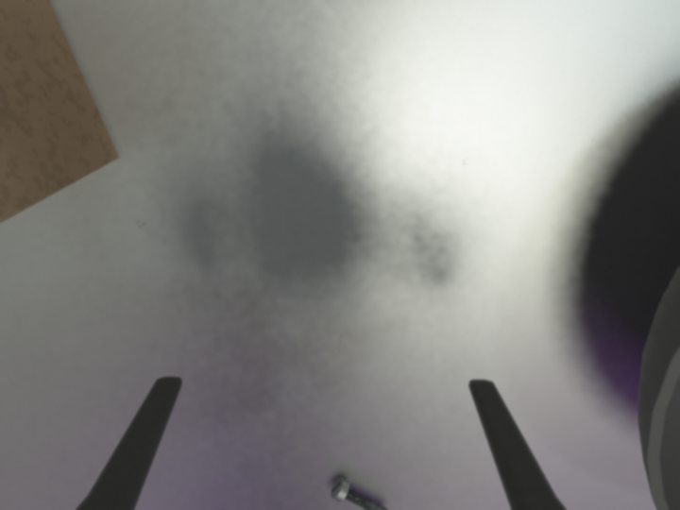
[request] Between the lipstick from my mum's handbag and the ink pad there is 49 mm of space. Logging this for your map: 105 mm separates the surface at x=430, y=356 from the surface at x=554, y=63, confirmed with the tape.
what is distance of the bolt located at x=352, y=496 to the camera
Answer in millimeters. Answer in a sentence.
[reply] That's 214 mm.
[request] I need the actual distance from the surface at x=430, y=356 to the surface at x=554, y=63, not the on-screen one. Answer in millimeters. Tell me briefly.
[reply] 105 mm
